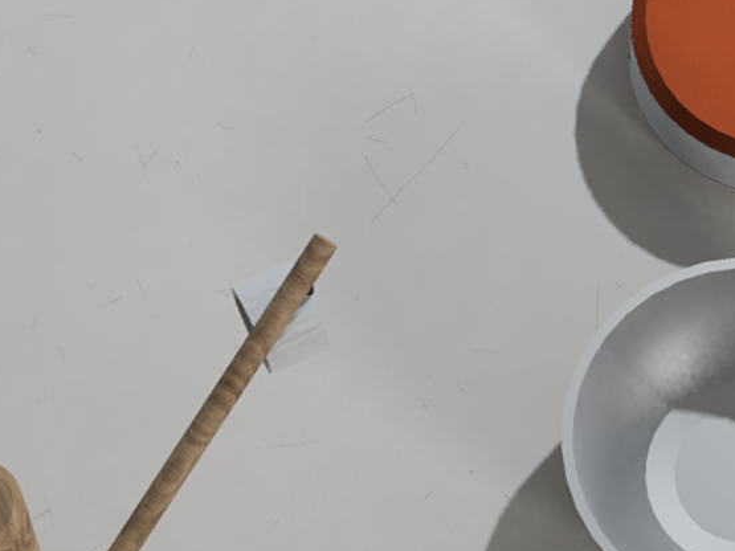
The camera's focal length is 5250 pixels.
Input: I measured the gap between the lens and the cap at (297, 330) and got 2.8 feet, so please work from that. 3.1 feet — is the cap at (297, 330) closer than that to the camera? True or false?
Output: True
